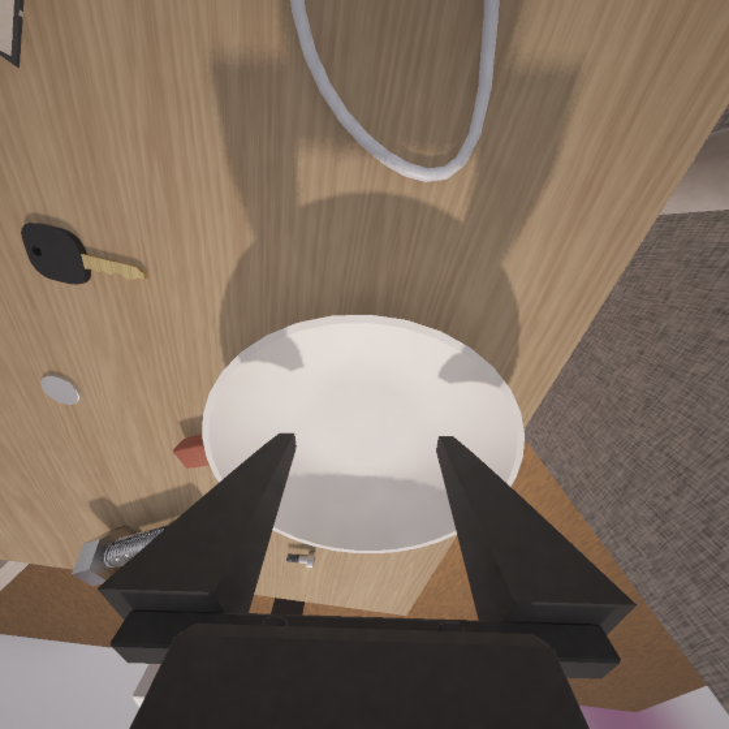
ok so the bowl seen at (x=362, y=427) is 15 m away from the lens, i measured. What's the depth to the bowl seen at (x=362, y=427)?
That 15 m doesn't fit this picture. I'd estimate 14.7 cm.
